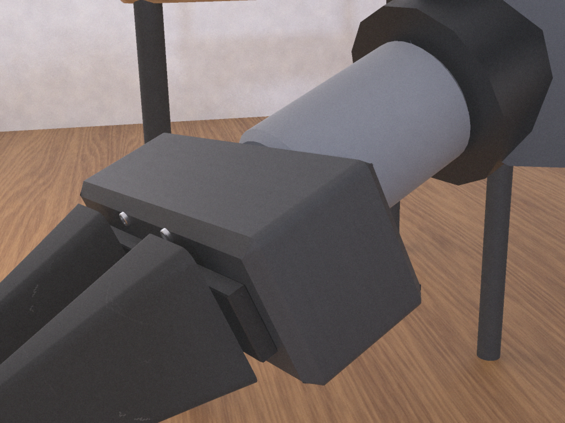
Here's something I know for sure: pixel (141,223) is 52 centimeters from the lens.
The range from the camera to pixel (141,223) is 52 centimeters.
